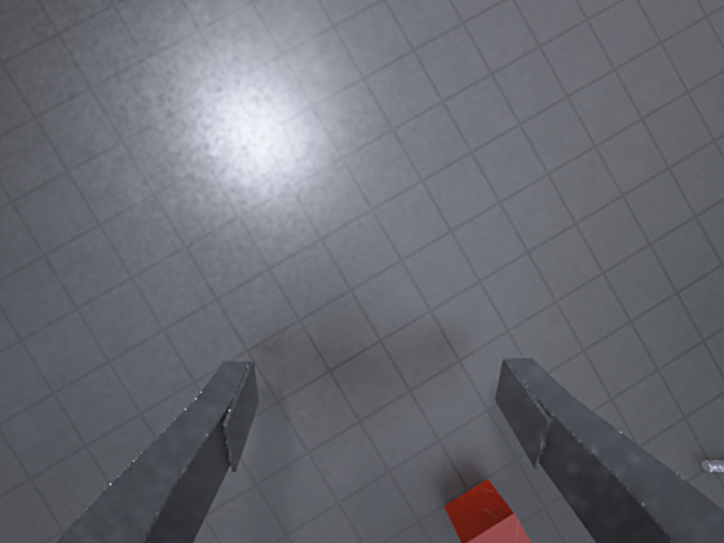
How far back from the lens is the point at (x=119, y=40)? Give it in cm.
Approximately 13 centimeters.
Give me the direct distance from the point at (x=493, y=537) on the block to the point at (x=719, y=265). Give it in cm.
Approximately 15.2 centimeters.
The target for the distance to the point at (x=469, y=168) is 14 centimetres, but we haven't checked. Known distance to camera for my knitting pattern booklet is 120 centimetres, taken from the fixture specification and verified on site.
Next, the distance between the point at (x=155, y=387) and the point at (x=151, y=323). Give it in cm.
Approximately 2.6 centimeters.
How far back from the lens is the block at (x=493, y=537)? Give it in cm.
Approximately 12.2 centimeters.
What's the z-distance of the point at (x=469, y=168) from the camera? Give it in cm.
Approximately 14.4 centimeters.
